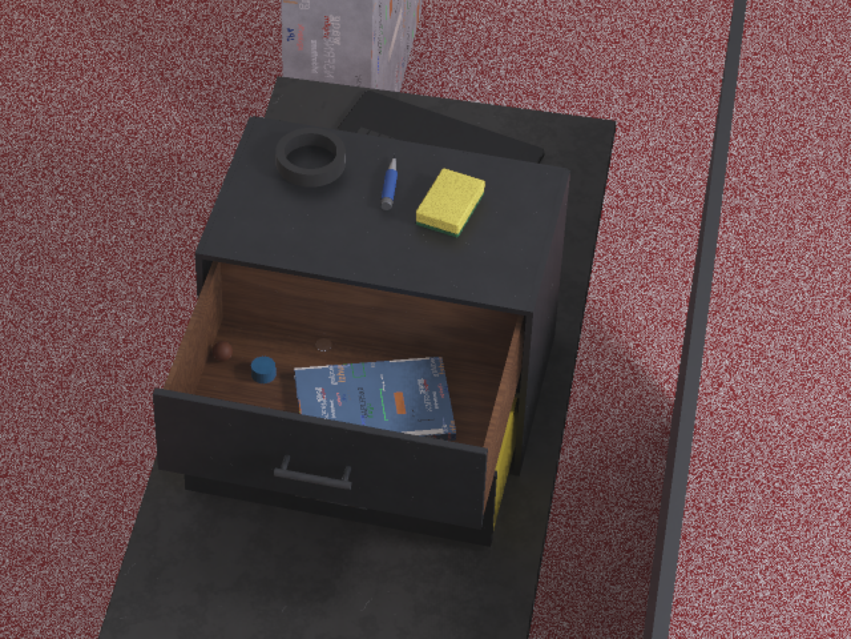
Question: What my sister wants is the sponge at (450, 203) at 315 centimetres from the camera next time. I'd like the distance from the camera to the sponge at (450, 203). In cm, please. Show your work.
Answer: Actual size ≈ 7.2 cm
Edges: (430, 190), (471, 215)
Apparent size = √((471 − 430)² + (215 − 190)²) = 48 px
Focal length ≈ 2500 px
Depth = focal length × actual size / apparent size = 2500 × 7.2 / 48 = 375.0 cm
